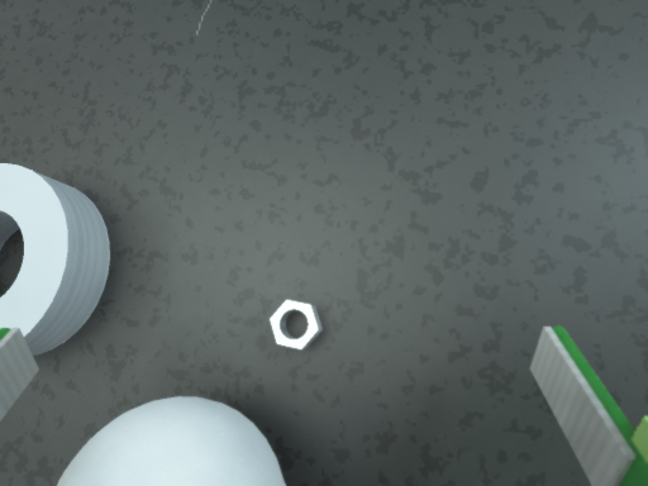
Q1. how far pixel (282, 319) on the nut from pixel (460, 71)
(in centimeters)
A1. They're about 9.5 centimetres apart.

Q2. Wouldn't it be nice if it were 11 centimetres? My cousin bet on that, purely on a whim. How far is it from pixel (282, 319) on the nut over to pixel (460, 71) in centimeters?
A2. Approximately 9.5 centimetres.

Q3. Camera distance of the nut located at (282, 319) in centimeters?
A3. About 12.9 centimetres.

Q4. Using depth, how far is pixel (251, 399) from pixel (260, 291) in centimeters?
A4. roughly 3.2 centimetres

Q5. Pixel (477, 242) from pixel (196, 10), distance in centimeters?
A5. Roughly 13.2 centimetres.

